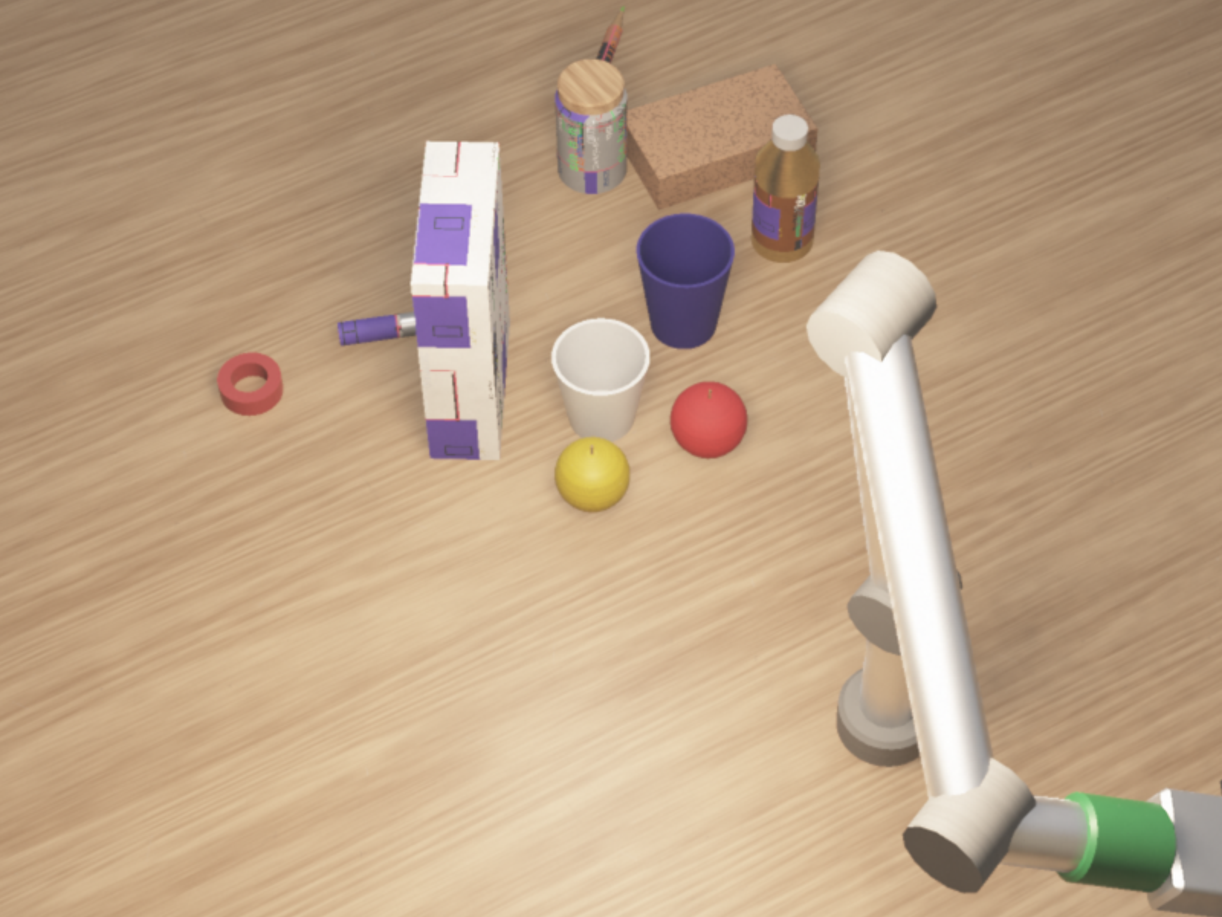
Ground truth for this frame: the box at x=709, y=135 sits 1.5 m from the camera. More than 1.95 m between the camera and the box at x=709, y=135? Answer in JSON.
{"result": false}
